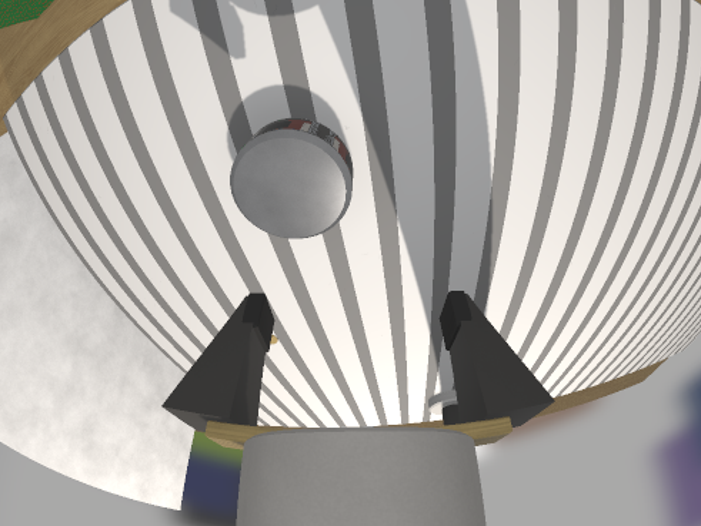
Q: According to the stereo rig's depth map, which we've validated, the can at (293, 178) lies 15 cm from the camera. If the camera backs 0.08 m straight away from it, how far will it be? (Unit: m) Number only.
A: 0.23
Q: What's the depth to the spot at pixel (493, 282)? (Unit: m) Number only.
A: 0.239
